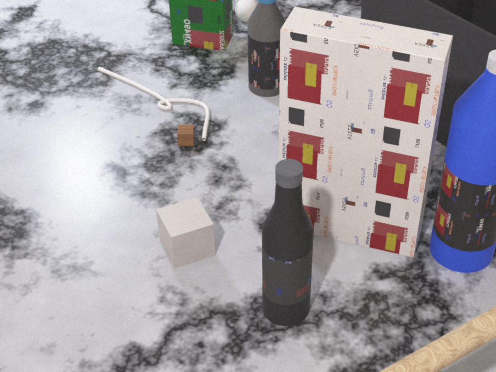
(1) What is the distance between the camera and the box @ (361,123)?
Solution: 104.8 centimeters
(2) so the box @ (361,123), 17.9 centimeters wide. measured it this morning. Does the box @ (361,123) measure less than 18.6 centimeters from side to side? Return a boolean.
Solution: True
